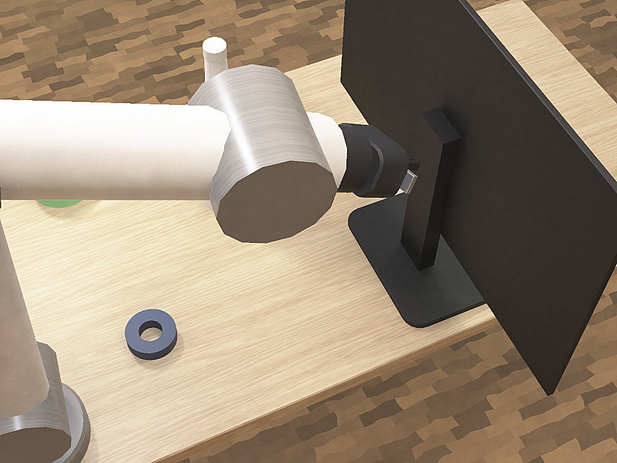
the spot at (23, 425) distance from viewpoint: 105.2 centimetres
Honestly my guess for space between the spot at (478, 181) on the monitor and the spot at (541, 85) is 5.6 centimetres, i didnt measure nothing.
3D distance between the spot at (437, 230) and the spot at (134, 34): 165.1 centimetres
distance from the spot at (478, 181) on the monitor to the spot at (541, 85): 52 centimetres
